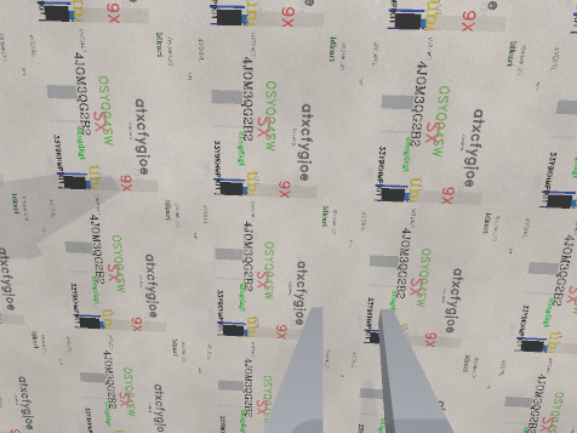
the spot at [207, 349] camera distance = 22.8 cm
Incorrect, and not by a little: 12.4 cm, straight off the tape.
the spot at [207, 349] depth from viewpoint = 12.4 cm
